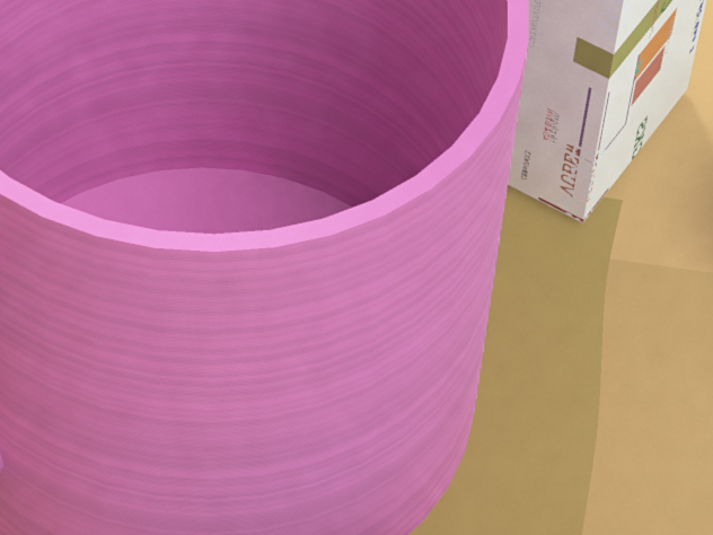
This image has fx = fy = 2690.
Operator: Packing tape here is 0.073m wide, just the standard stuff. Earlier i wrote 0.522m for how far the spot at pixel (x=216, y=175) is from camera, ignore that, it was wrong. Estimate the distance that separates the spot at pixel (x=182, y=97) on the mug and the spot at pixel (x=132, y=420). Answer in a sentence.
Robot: It comes to 0.09m.
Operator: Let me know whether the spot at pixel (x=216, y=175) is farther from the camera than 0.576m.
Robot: No.
